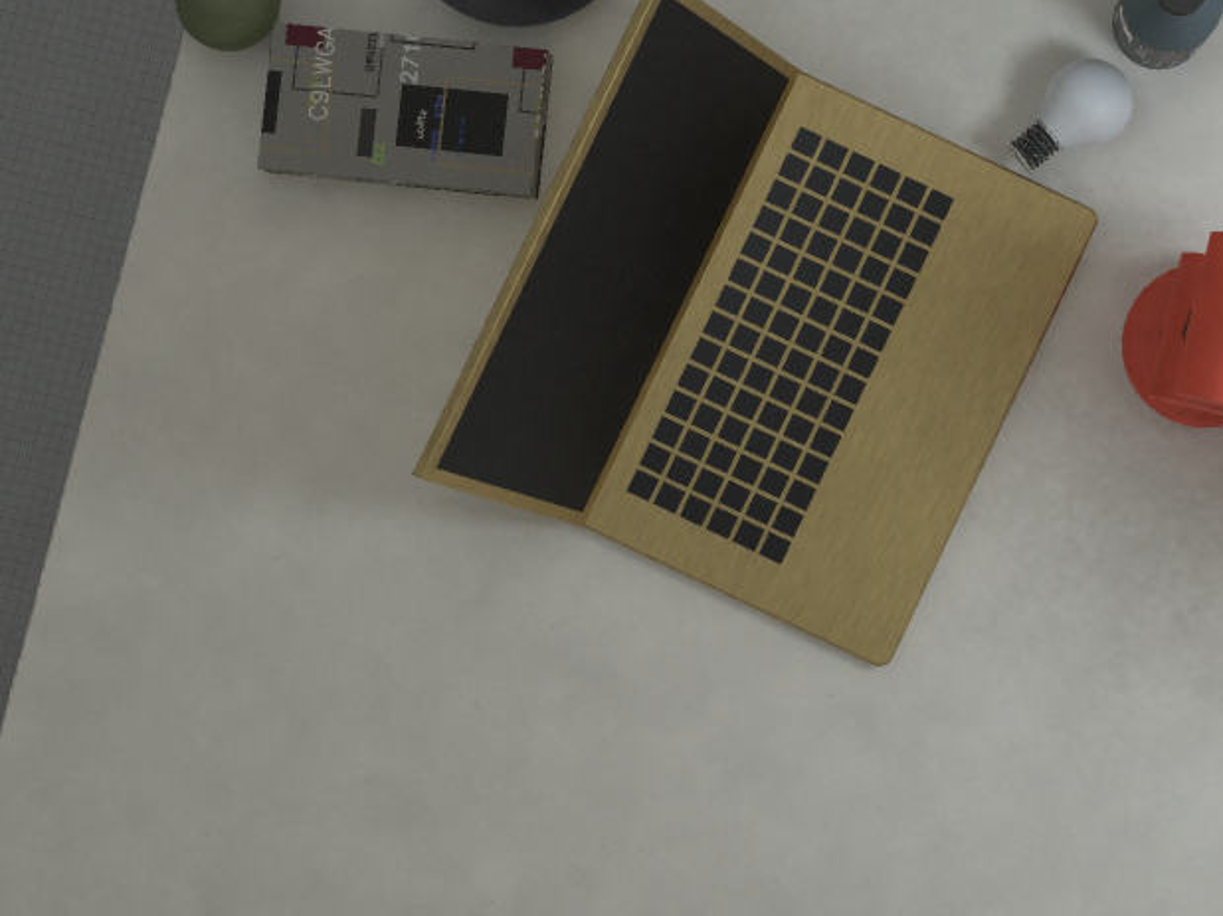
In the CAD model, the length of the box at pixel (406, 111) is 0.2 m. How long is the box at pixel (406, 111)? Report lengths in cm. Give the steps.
True size ≈ 20.0 cm (your figure)
No estimate is needed, so the answer is 20.0 cm.
